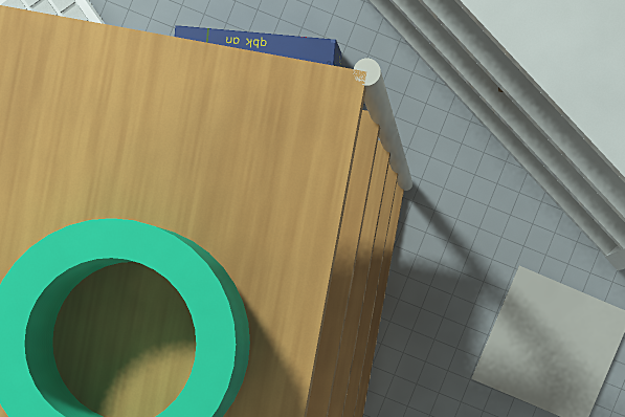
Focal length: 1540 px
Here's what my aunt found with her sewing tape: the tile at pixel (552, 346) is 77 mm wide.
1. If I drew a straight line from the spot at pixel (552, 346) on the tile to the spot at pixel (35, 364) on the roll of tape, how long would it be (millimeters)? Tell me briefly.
Straight line: 506 mm.
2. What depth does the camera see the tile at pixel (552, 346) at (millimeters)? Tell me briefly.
The depth is 966 mm.
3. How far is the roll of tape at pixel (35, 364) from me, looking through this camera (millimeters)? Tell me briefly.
The camera is 502 mm from the roll of tape at pixel (35, 364).
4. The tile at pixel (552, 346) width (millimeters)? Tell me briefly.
I'll go with the given 77 mm.
